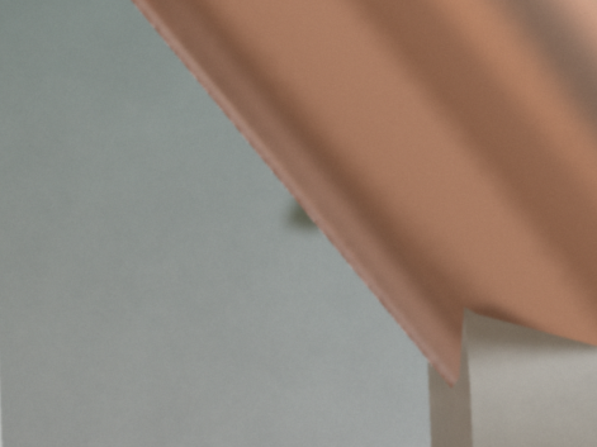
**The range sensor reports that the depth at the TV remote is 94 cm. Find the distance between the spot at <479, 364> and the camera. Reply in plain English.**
The spot at <479, 364> sits 67.3 cm from the camera.

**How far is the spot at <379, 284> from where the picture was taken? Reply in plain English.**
Measured from the camera, the spot at <379, 284> is 68.6 cm away.

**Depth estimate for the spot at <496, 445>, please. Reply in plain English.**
Relative to the camera, the spot at <496, 445> sits at a depth of 67.2 cm.

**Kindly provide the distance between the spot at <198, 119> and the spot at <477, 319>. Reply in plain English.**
The direct distance between the spot at <198, 119> and the spot at <477, 319> works out to 32.7 cm.

